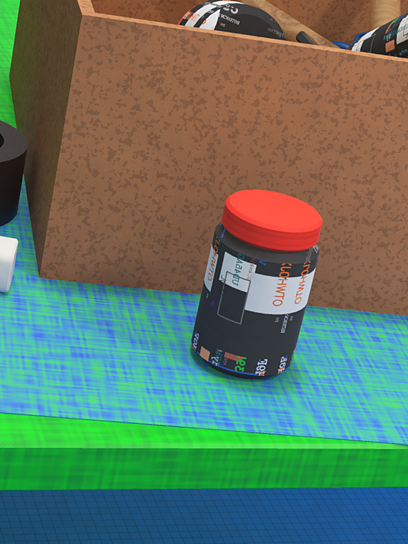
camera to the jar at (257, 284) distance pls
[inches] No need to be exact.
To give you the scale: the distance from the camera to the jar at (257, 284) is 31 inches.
31
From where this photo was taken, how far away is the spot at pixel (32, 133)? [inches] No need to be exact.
40
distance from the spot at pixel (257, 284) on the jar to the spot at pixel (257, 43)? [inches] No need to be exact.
6
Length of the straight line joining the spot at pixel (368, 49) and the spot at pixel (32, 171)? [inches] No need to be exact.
10
